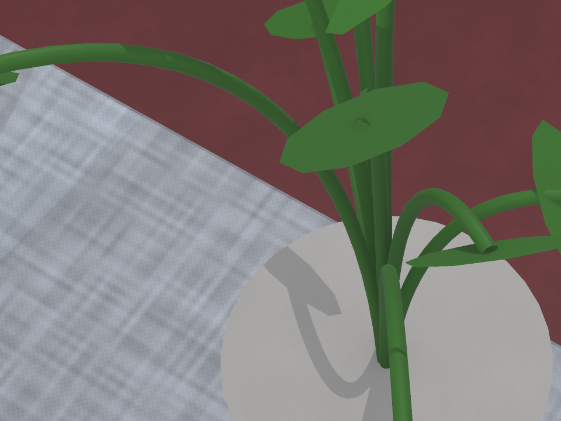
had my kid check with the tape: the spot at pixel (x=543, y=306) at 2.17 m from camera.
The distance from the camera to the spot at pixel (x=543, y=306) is 2.17 m.
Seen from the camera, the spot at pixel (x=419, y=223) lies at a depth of 0.78 m.
